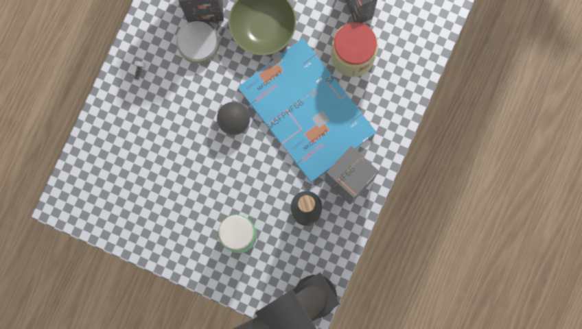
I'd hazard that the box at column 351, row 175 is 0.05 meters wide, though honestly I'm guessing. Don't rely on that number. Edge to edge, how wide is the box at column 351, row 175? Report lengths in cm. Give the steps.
Depth ~ 228.9 cm
Edges: (336, 162), (364, 188)
Apparent span = sqrt((364 - 336)**2 + (188 - 162)**2) = 38 px
Focal length ~ 1240 px
Actual span = depth * apparent span / focal length = 228.9 * 38 / 1240 = 7.0 cm
